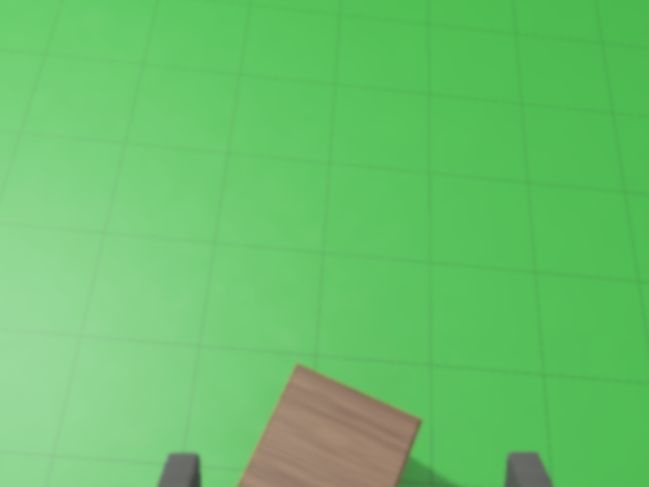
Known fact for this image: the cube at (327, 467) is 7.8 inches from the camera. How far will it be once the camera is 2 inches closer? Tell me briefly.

Going by the figure you gave, it's 5.8 inches.

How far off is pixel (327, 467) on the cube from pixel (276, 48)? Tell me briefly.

7.4 inches

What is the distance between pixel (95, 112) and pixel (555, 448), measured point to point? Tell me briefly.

8.4 inches

